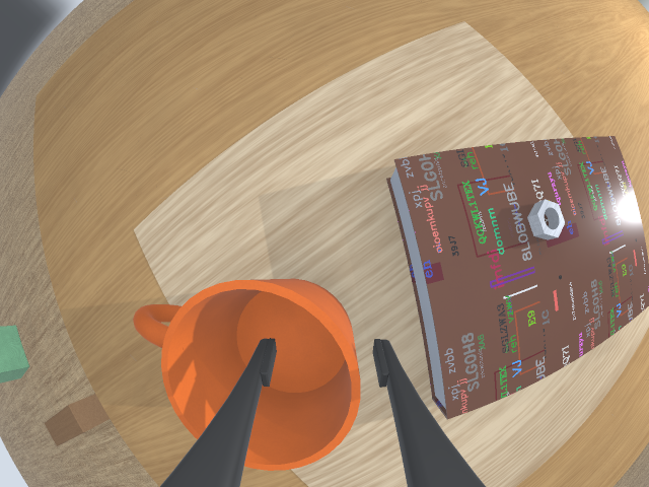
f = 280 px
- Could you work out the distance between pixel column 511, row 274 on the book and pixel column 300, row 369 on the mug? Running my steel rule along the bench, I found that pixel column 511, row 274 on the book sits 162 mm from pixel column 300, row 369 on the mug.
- 162 mm.
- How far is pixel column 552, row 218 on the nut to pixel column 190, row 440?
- 351 mm.
